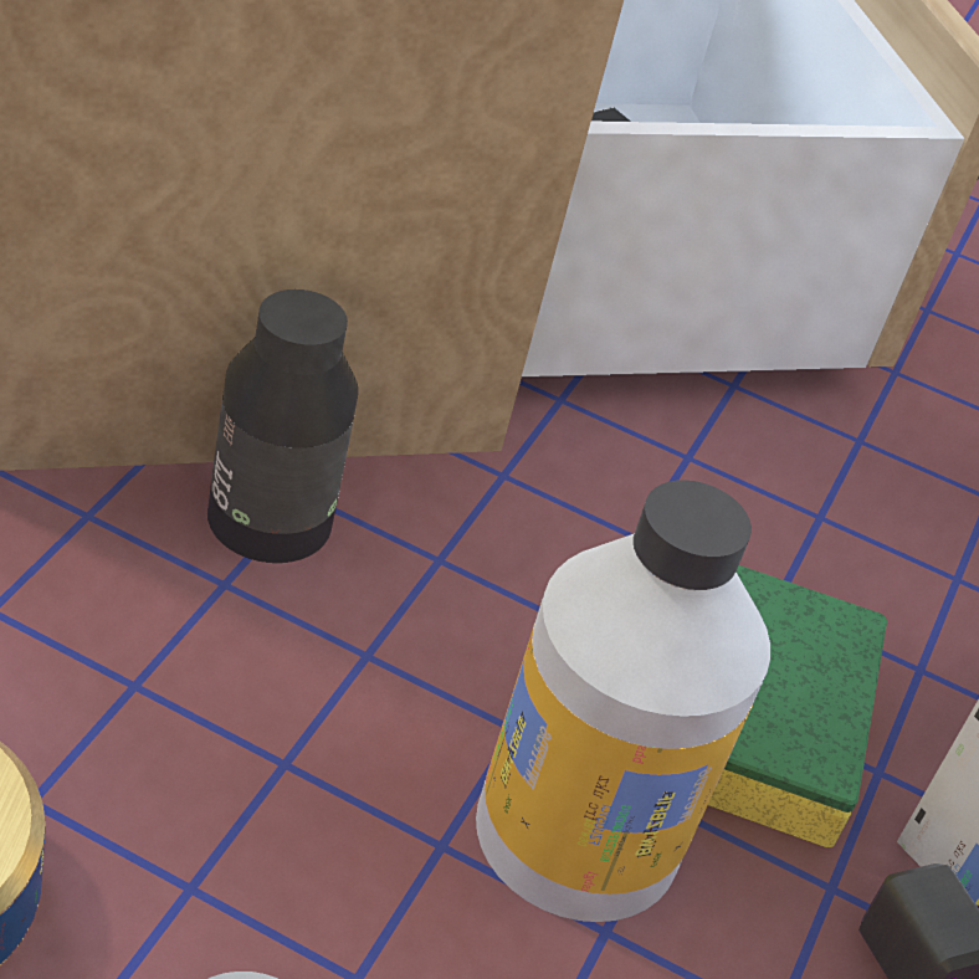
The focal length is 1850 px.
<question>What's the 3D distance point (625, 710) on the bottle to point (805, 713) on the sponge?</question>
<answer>13.3 cm</answer>
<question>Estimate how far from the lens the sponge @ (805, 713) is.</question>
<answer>62.1 cm</answer>
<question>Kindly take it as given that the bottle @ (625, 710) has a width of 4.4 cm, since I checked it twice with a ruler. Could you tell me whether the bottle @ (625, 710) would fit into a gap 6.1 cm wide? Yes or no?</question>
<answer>yes</answer>
